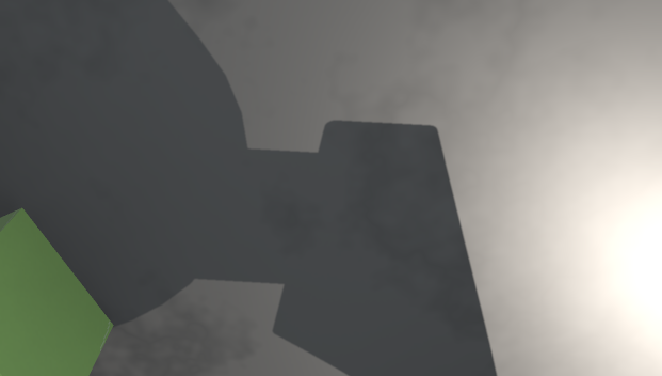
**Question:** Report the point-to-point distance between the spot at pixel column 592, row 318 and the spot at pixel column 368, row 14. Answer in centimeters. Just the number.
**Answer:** 6.8

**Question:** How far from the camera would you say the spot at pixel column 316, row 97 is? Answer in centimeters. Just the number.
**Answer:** 9.6

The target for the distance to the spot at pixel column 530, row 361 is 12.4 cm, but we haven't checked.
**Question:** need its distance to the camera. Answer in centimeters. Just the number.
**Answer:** 11.9

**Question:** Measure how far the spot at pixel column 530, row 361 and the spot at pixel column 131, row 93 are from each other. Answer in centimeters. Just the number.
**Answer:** 8.6

